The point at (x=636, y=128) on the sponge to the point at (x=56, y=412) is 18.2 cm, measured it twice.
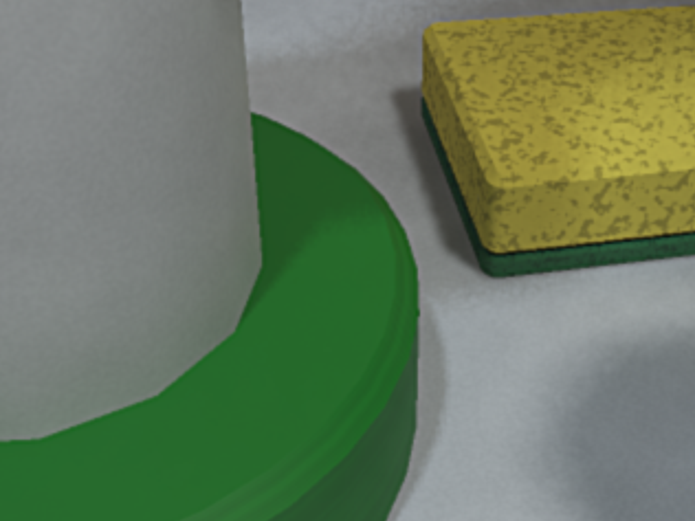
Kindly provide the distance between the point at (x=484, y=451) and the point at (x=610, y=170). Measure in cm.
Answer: 8.6 cm
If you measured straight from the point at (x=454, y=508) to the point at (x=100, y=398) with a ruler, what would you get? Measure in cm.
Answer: 8.7 cm
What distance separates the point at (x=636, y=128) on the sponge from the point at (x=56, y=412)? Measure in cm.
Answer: 18.2 cm
